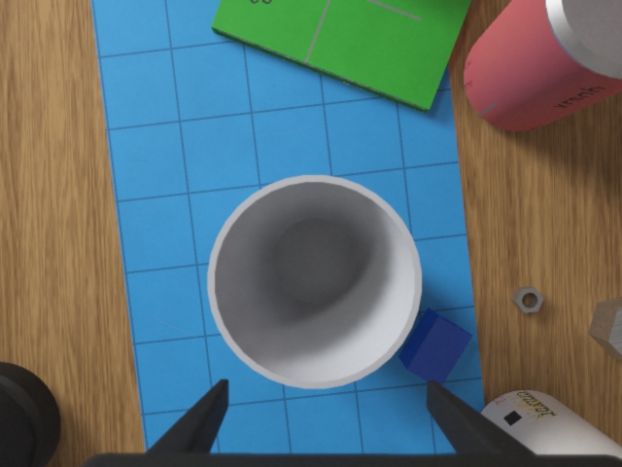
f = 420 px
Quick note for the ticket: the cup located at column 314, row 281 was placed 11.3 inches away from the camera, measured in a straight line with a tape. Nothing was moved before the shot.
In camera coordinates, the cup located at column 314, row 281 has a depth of 11.3 inches.
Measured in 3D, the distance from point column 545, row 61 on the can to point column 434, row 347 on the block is 6.7 inches.
